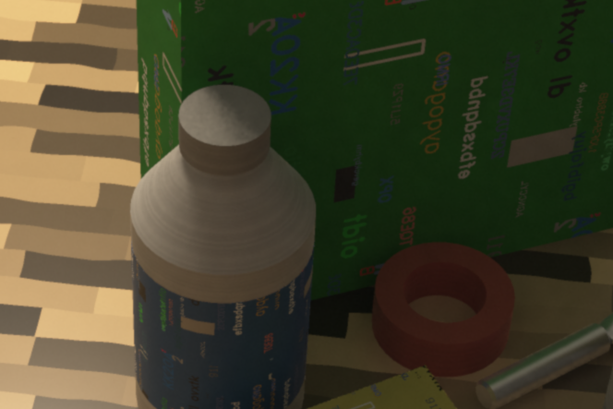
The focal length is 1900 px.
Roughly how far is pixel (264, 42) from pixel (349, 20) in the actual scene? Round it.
3 cm
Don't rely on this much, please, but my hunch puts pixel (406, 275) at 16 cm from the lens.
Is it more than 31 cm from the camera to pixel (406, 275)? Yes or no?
yes
